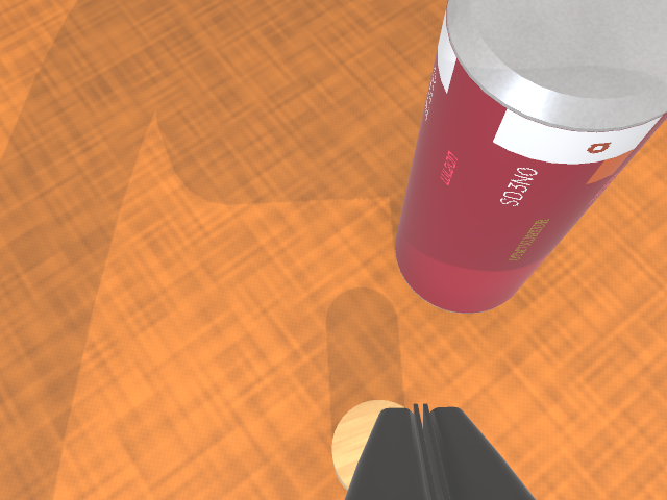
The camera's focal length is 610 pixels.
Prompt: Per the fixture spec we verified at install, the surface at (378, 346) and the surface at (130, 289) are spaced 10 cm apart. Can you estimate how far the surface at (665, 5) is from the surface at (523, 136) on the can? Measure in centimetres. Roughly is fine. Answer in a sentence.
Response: It comes to 4 cm.

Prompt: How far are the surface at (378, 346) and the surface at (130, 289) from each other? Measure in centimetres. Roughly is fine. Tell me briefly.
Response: Using the given value, 10 cm.

